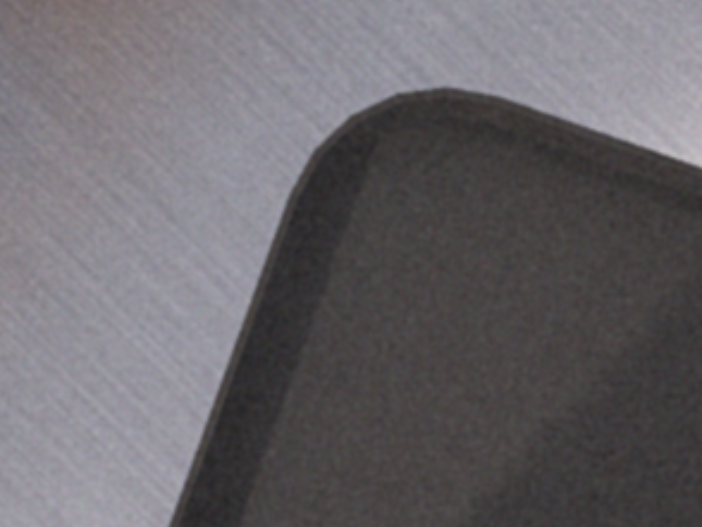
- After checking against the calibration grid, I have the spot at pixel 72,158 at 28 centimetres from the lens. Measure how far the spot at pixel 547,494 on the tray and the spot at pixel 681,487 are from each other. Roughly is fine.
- ~5 centimetres.
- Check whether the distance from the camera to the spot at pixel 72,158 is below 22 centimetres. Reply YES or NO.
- NO.
